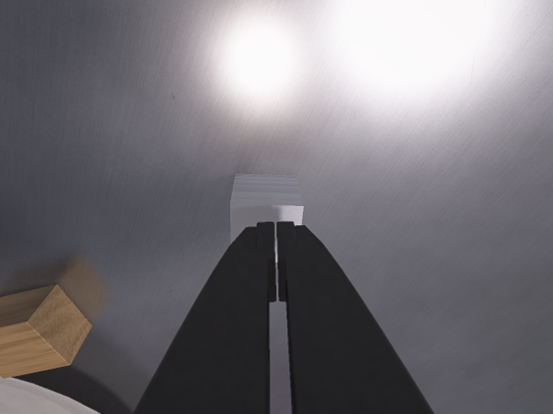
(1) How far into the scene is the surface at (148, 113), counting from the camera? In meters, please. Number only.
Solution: 0.137
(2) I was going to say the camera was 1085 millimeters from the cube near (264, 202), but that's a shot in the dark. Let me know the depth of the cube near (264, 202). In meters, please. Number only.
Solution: 0.13
